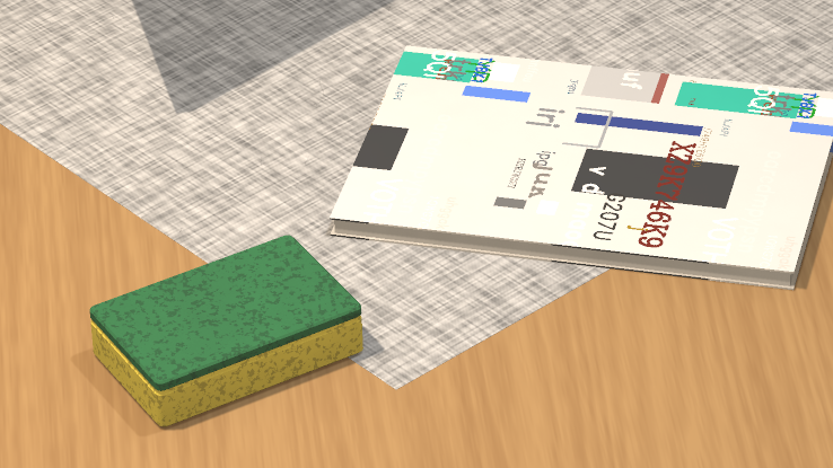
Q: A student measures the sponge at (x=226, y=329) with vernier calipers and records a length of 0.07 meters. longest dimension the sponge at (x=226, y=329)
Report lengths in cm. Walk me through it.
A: Physical size = 7.0 cm (given)
Answer: 7.0 cm
